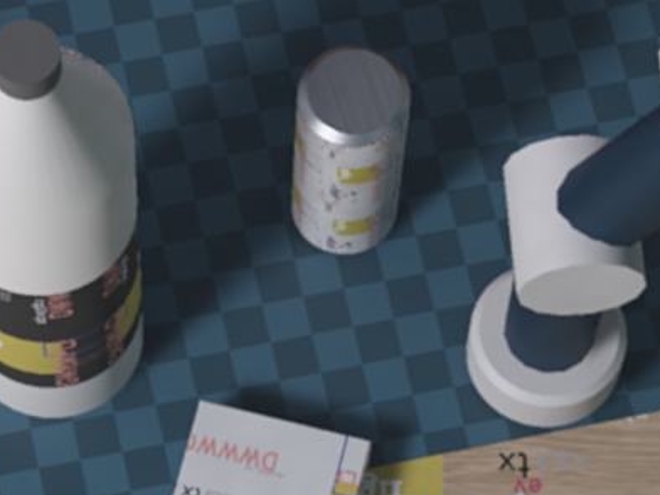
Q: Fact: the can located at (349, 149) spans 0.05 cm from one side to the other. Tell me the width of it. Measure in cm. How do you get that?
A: 0.05 cm can't be right, so I'll go by the picture.
Depth ≈ 168.7 cm
Edge pixels: (295, 145), (402, 154)
Span in pixels = √((402 − 295)² + (154 − 145)²) = 107 px
Focal length ≈ 3520 px
Physical span = depth × span in pixels / focal length = 168.7 × 107 / 3520 = 5.1 cm
